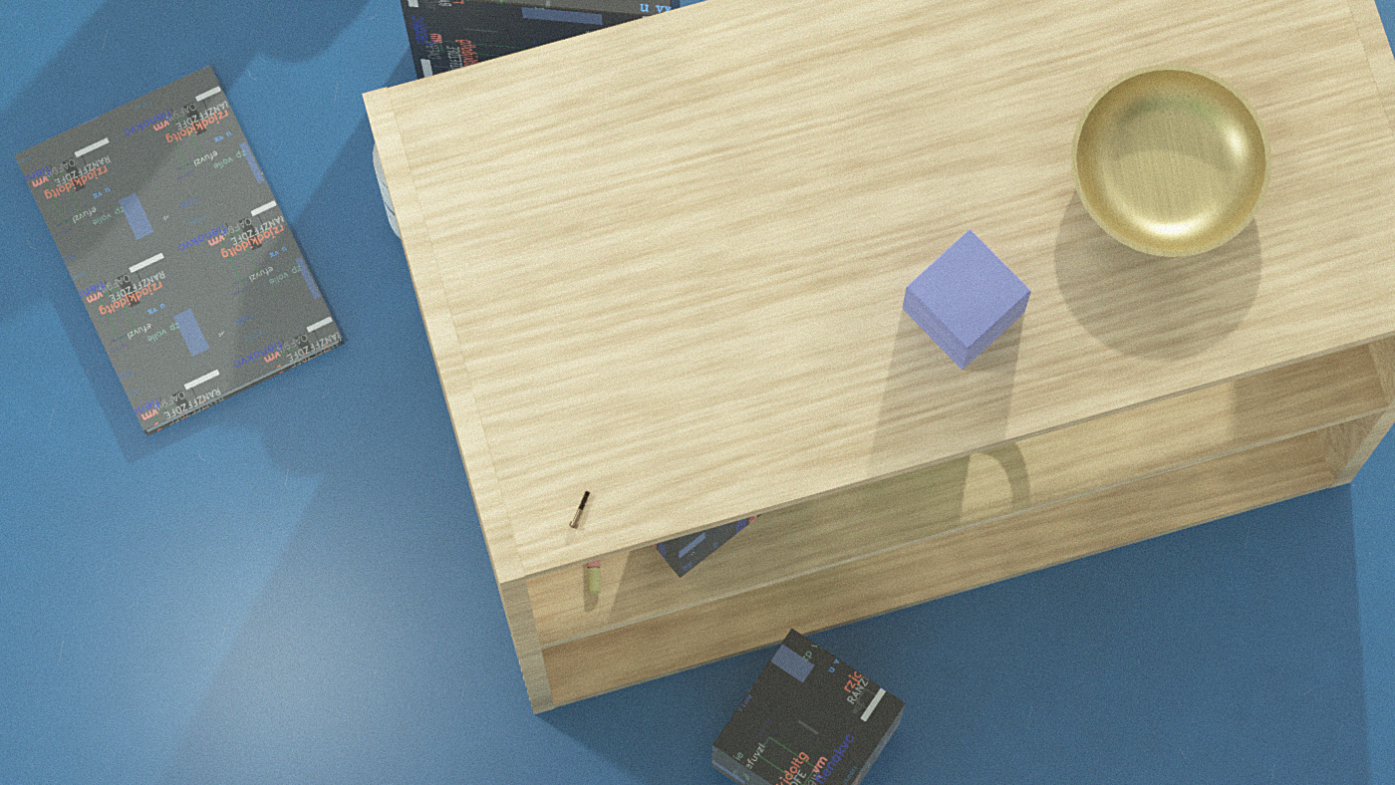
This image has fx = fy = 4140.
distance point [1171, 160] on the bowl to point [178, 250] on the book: 2.3 feet.
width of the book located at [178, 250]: 0.4 feet.
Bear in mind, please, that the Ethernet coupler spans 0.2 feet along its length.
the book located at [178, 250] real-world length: 0.7 feet.
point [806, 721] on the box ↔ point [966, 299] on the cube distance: 1.4 feet.
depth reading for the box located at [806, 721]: 8 feet.
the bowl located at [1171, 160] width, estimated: 0.3 feet.
